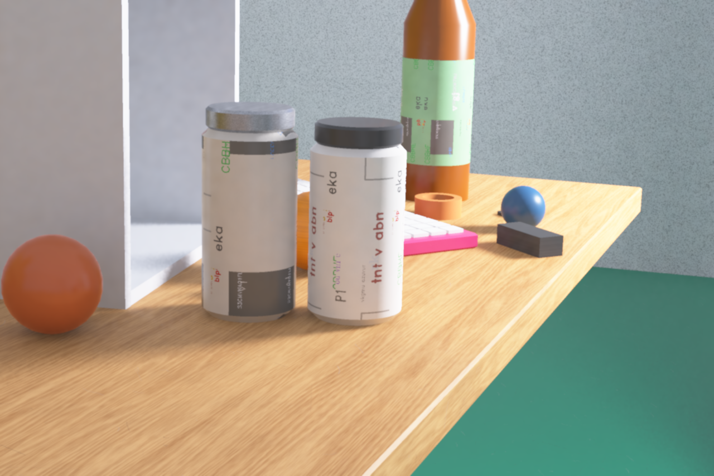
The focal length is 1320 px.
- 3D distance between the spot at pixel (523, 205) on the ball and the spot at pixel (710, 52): 303 centimetres.
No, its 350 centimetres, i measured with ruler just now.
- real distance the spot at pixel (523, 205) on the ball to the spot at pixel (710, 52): 350 centimetres.
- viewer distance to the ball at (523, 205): 143 centimetres.
